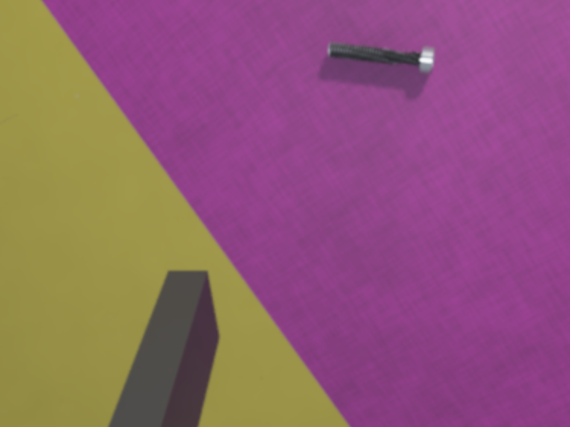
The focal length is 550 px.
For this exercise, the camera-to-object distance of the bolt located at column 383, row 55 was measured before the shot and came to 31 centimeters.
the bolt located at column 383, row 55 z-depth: 31 centimeters.
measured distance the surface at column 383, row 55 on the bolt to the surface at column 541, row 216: 13.7 centimeters.
